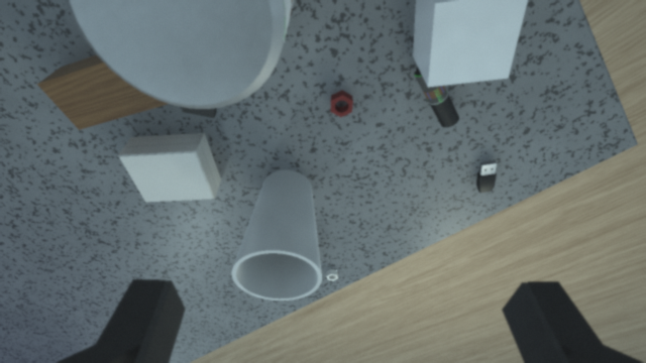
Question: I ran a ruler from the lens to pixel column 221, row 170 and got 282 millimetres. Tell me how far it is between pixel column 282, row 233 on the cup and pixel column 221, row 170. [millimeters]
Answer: 93

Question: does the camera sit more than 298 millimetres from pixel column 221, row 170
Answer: no

